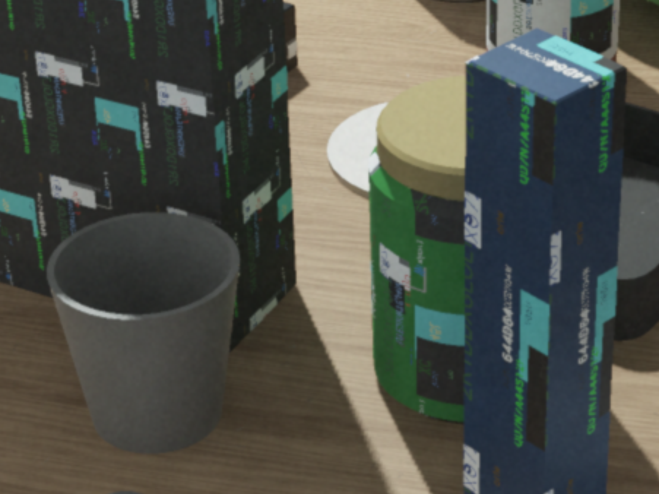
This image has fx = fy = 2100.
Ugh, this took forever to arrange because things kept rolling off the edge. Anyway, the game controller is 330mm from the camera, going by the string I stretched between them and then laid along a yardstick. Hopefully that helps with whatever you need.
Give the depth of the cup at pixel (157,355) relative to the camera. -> About 832mm
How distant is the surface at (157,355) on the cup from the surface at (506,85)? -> About 205mm
